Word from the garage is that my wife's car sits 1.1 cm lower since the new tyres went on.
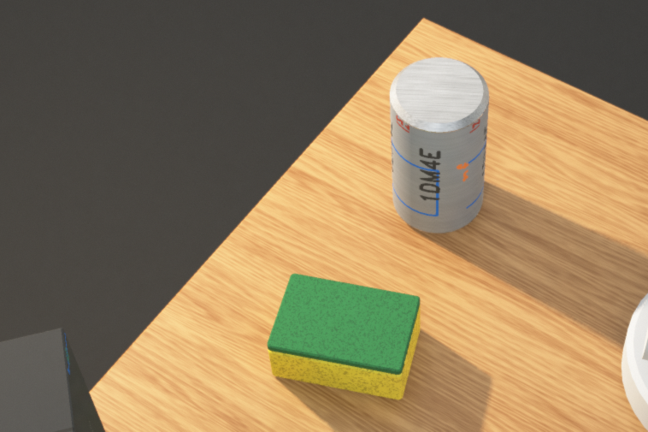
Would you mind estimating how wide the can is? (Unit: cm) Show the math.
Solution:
Distance ≈ 86.6 cm
Opposite edges: (391, 145), (486, 145)
Apparent span = 486 - 391 = 95 px
Focal length ≈ 1290 px
Physical span = distance * apparent span / focal length = 86.6 * 95 / 1290 = 6.4 cm
